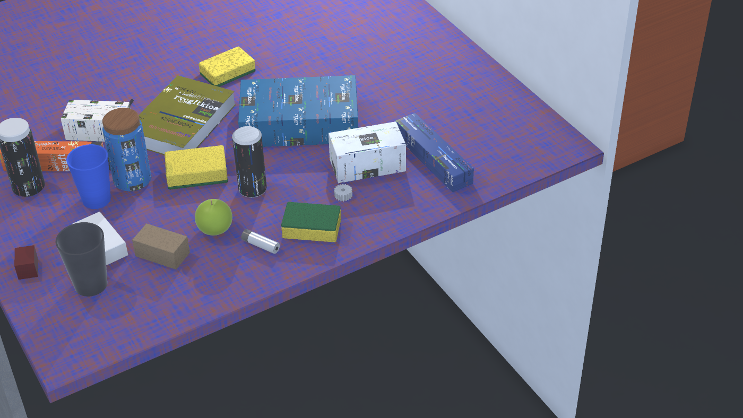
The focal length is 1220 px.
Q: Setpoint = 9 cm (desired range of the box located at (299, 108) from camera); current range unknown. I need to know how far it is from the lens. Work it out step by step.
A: Real span ≈ 22.9 cm
Opposite edges: (239, 113), (357, 109)
Span in the image = sqrt((357 - 239)^2 + (113 - 109)^2) = 118 px
Depth = focal length * real span / span in the image = 1220 * 22.9 / 118 = 236.8 cm
